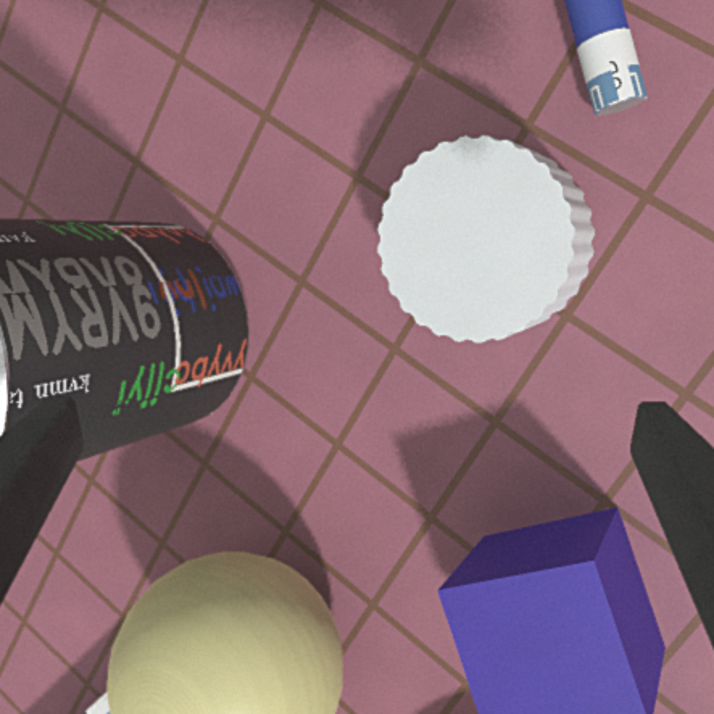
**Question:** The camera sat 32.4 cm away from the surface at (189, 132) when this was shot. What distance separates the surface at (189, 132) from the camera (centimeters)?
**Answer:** That's 32.4 cm.

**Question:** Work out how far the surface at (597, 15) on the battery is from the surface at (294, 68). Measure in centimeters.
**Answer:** Straight line: 11.5 cm.

